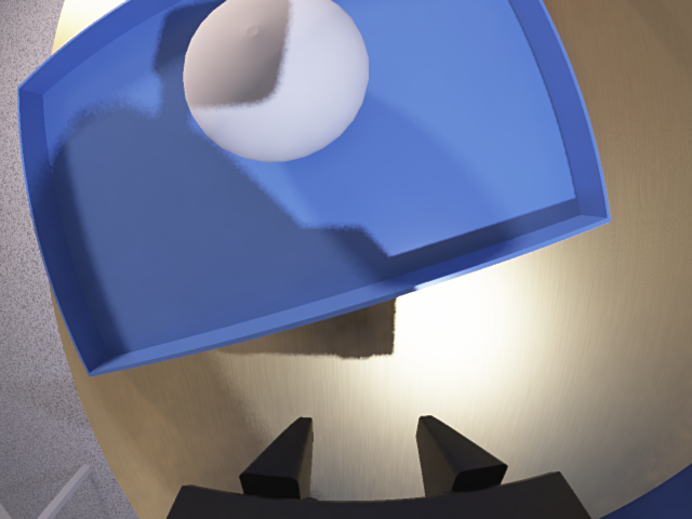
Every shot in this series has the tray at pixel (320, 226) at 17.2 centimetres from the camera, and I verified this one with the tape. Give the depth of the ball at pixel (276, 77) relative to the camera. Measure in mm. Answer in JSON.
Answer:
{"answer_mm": 90}
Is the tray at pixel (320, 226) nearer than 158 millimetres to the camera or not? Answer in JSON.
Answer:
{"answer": false}
